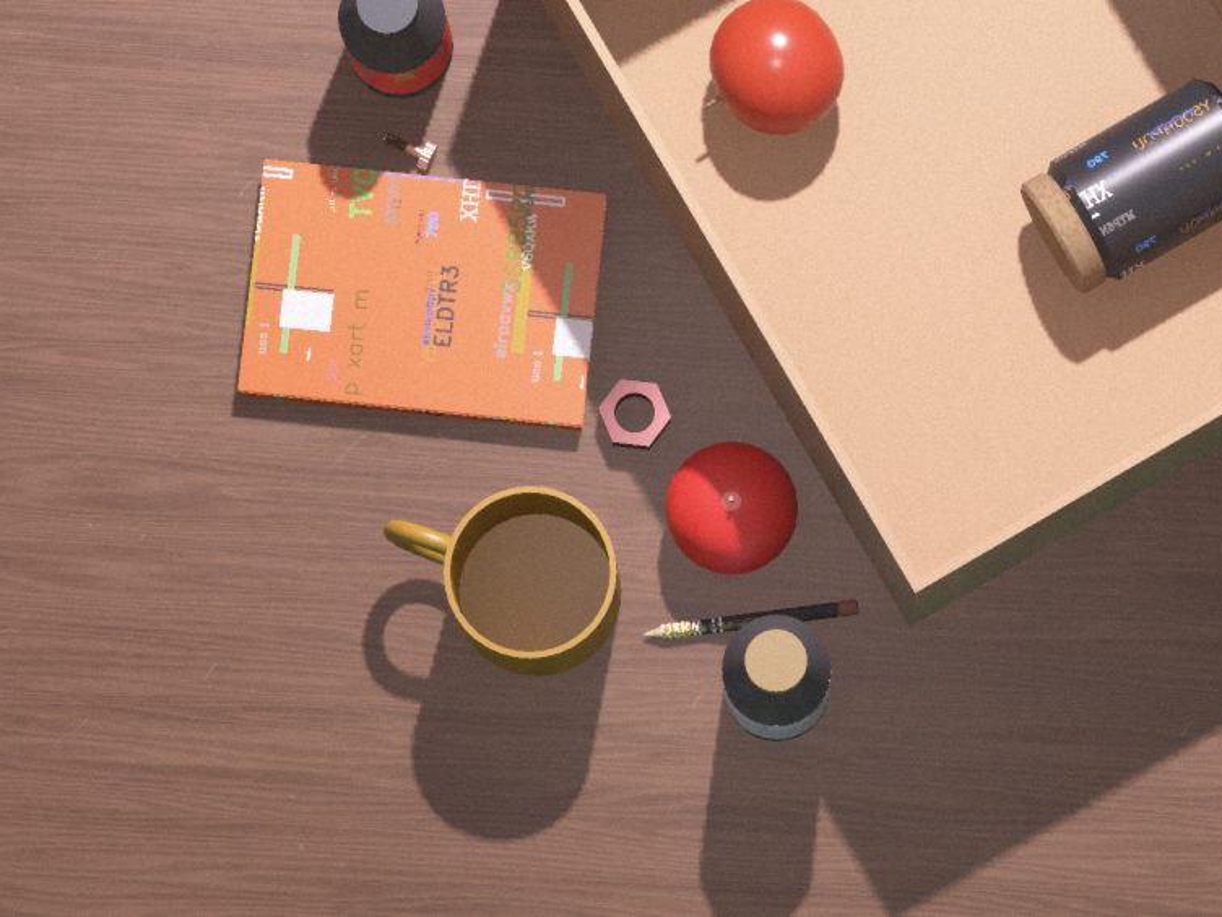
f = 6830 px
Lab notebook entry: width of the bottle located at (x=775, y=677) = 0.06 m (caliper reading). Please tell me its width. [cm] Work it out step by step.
True size ≈ 6.0 cm (given)
Answer: 6.0 cm
